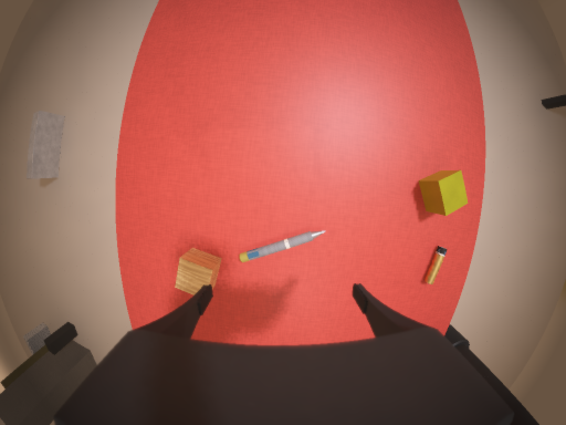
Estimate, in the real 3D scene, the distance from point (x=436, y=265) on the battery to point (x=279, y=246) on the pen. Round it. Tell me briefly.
Around 0.2 m, point to point.

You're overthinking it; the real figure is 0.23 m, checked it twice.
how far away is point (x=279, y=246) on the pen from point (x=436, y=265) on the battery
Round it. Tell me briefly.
It comes to 0.23 m.

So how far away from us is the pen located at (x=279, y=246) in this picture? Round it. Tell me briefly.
0.26 m.

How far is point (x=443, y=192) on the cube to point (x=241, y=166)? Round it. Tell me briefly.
I get 0.25 m.

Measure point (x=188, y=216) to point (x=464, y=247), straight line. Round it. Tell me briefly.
Straight line: 0.42 m.

